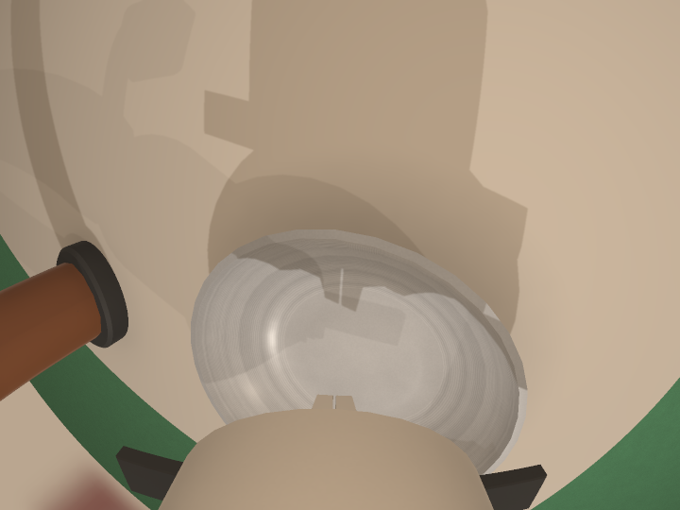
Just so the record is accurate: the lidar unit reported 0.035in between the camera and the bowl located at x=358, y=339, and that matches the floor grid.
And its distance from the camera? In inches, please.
About 6in, going by the photo. Is 0.035in a typo?
